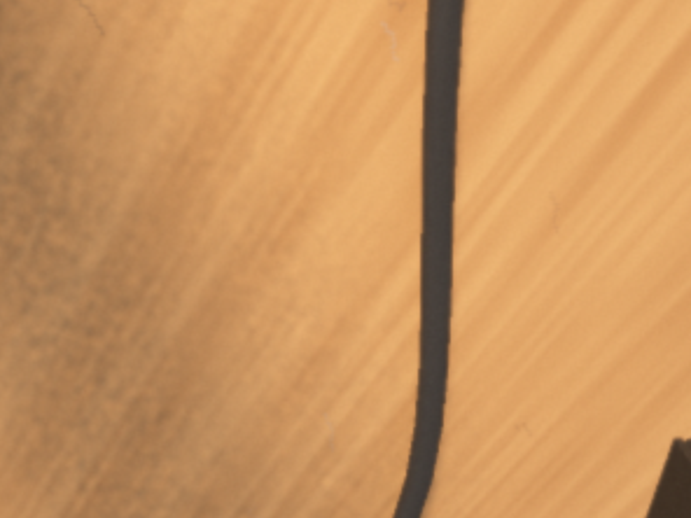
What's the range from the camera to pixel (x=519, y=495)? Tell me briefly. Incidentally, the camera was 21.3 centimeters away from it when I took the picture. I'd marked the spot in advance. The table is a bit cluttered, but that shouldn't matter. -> 21.3 centimeters, as you mentioned.
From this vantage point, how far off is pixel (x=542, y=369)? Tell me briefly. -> Depth: 19.5 centimeters.
